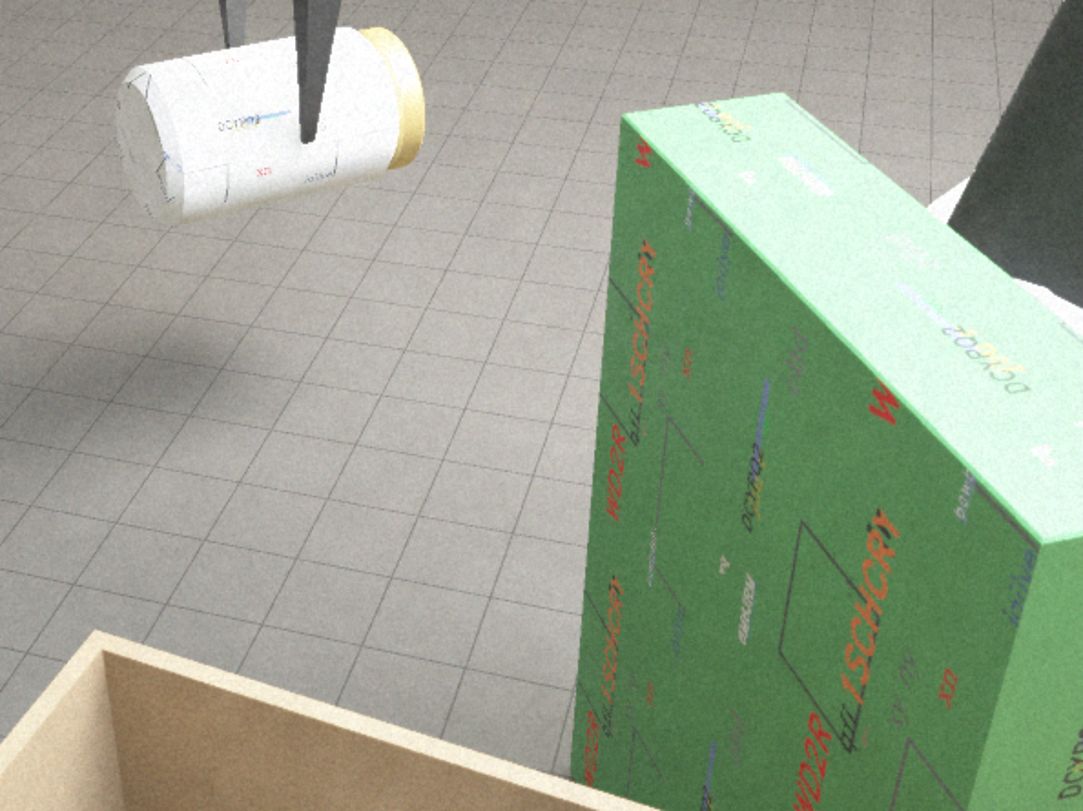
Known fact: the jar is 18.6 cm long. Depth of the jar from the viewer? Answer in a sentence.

The camera sees the jar at a depth of 89.6 cm.

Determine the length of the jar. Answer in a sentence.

The span of the jar along its longest direction is 18.6 cm.

